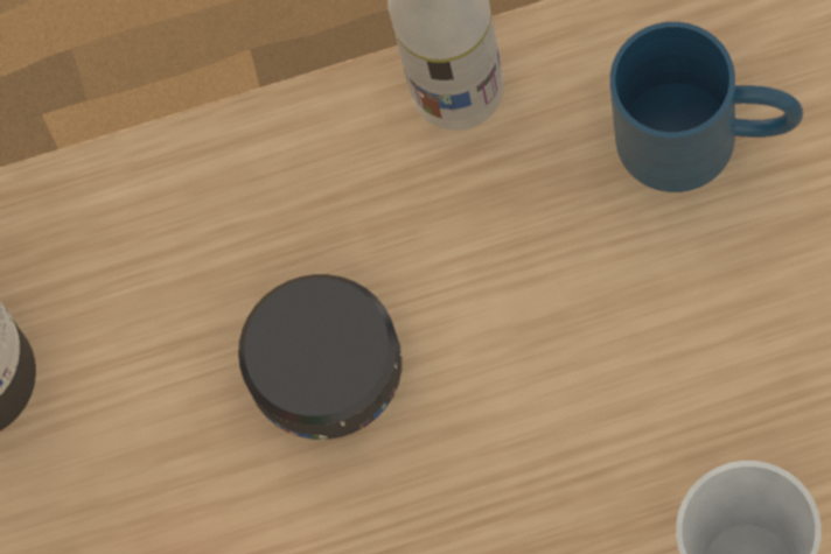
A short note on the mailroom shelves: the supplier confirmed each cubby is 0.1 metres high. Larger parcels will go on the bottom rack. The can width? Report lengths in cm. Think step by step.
Depth ~ 156.3 cm
Endpoints: (244, 382), (394, 332)
Apparent size = sqrt((394 - 244)**2 + (382 - 332)**2) = 158 px
Focal length ~ 2950 px
Physical size = depth * apparent size / focal length = 156.3 * 158 / 2950 = 8.4 cm
